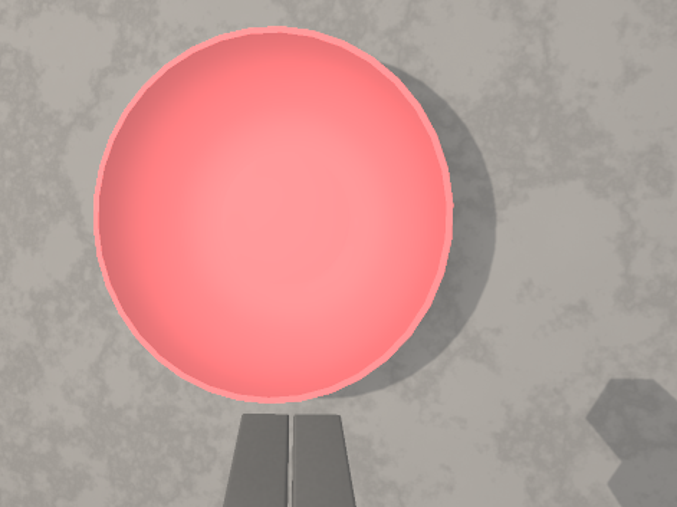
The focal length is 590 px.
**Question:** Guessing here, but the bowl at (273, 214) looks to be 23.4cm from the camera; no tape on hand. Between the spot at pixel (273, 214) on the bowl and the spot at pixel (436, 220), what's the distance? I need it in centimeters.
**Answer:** 9.5cm or so.

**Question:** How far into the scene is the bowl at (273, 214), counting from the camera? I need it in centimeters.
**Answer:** Roughly 32.8cm from the viewpoint.

